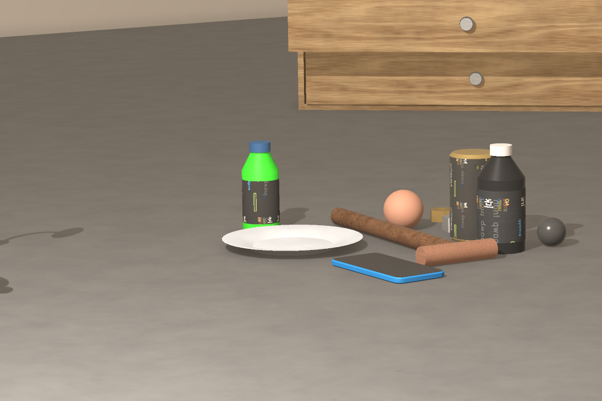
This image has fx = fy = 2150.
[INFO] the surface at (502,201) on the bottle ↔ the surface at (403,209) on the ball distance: 21 centimetres.
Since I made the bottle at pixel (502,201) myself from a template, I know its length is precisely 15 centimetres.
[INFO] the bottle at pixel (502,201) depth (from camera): 290 centimetres.
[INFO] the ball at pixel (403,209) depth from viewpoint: 307 centimetres.
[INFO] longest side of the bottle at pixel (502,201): 15 centimetres.
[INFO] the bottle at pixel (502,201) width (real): 7 centimetres.
